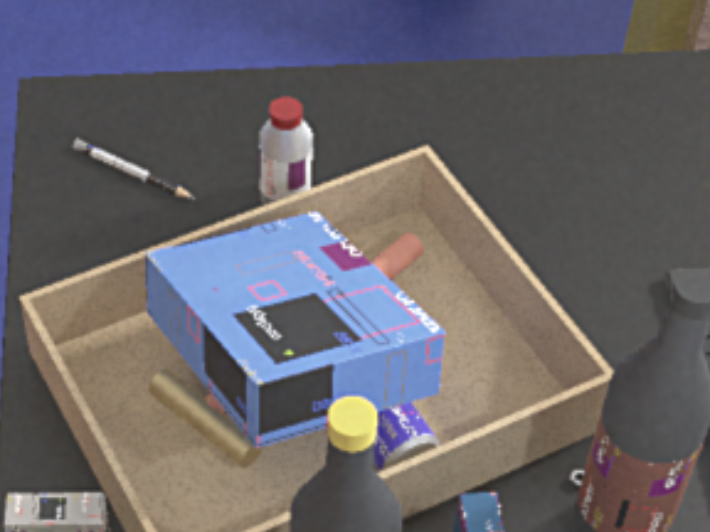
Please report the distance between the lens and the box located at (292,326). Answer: 120.6 cm.
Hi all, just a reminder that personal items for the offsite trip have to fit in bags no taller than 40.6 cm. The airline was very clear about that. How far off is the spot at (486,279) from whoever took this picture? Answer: 140.8 cm.
